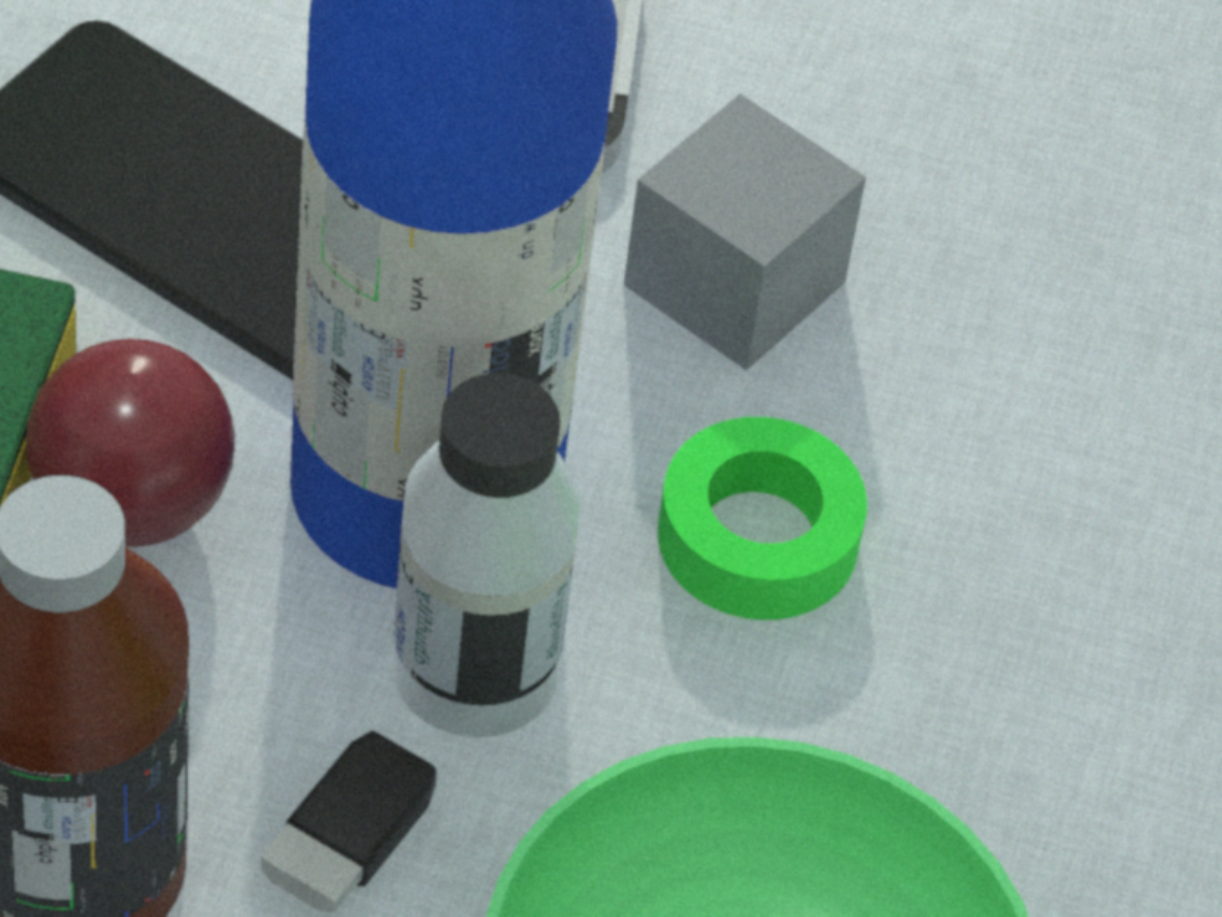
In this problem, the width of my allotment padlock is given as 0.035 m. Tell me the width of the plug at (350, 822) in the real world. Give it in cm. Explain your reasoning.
Depth ~ 109.0 cm
Edge pixels: (311, 790), (389, 853)
Size in pixels = sqrt((389 - 311)**2 + (853 - 790)**2) = 100 px
Focal length ~ 4210 px
Actual size = depth * size in pixels / focal length = 109.0 * 100 / 4210 = 2.6 cm
